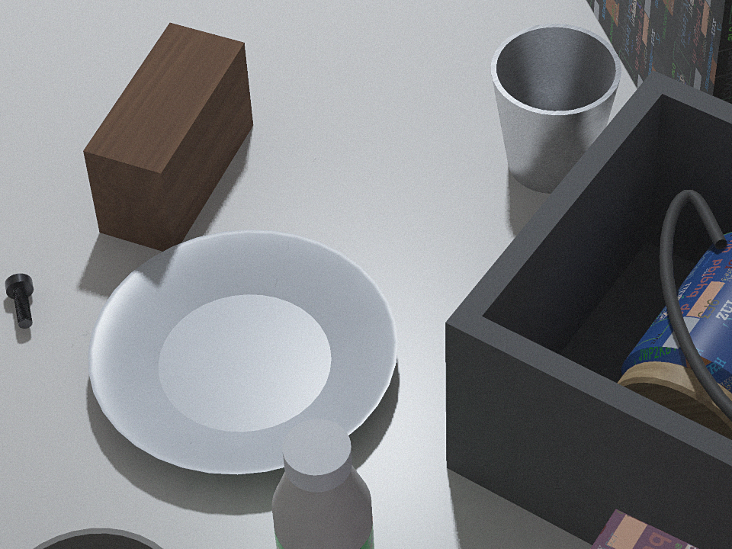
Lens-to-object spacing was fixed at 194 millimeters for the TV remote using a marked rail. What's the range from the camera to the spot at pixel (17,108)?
The depth of the spot at pixel (17,108) is 1258 millimeters.
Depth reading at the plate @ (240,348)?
Measured from the camera, the plate @ (240,348) is 1130 millimeters away.
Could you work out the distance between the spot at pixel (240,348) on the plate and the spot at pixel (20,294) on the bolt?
Taking depth into account, the spot at pixel (240,348) on the plate and the spot at pixel (20,294) on the bolt are 127 millimeters apart.
